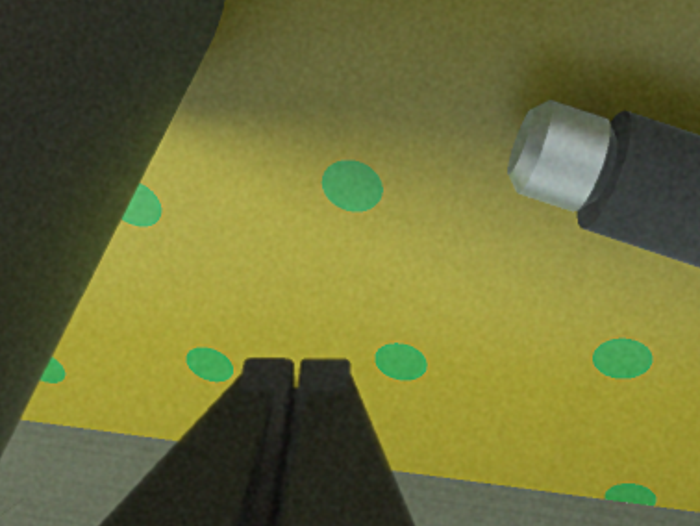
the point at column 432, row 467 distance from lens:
19.7 centimeters
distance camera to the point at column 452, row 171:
14 centimeters
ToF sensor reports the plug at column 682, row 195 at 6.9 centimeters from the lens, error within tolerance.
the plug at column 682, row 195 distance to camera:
6.9 centimeters
